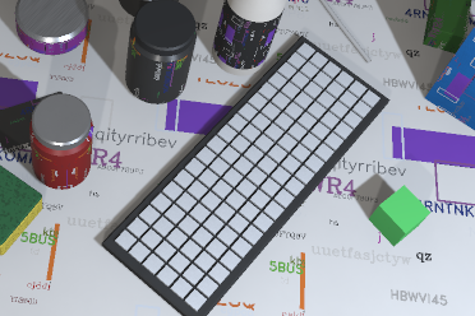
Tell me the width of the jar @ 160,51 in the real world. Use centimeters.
approximately 6.6 centimeters
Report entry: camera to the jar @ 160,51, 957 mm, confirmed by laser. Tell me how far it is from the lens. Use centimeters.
95.7 centimeters
